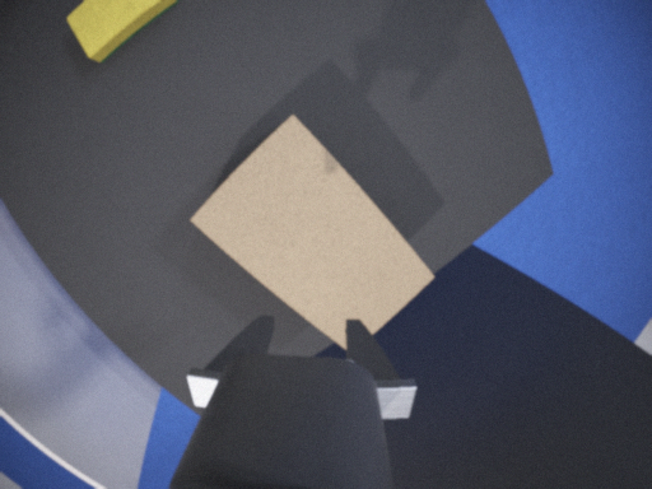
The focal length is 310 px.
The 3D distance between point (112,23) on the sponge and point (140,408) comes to 0.662 m.
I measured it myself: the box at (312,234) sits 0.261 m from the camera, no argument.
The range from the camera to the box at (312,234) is 0.261 m.
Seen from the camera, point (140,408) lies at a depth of 0.504 m.
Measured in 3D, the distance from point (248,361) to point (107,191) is 0.32 m.
